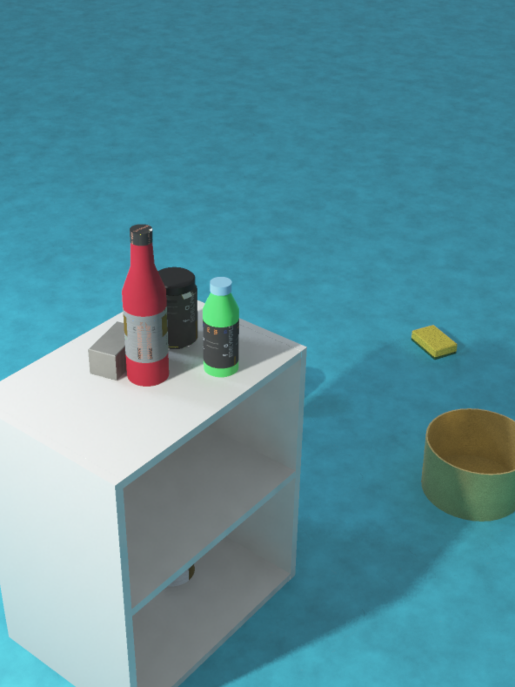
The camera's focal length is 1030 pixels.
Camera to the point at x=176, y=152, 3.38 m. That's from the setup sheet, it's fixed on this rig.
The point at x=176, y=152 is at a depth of 3.38 m.
